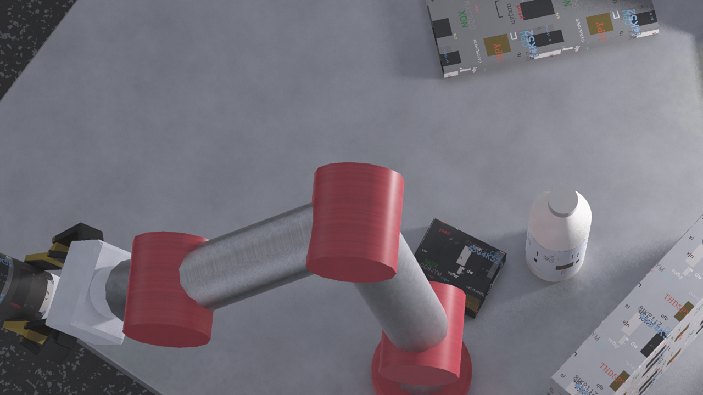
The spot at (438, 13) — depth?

around 3.21 m

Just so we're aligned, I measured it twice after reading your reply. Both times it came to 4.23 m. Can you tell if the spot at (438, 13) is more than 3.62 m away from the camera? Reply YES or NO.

YES

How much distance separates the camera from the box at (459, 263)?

around 4.11 m

